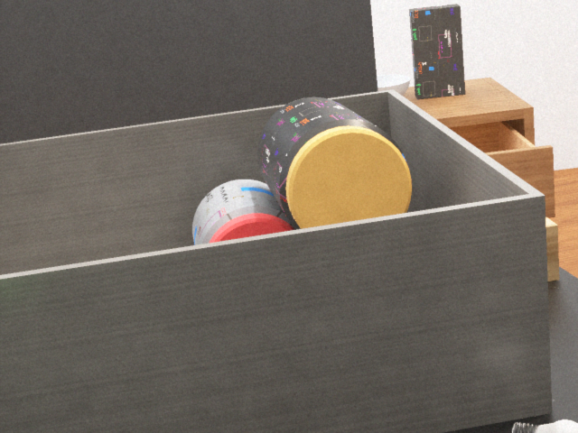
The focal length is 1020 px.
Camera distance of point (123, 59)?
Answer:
39.6 in.
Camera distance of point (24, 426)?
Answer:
19.3 in.
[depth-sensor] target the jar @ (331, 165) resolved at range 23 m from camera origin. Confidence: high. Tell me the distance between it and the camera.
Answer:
About 23.1 in, going by the photo. Is 23 m a typo?
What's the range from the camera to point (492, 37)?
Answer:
143.9 in.
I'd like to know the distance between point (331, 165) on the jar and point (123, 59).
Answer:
18.7 in.
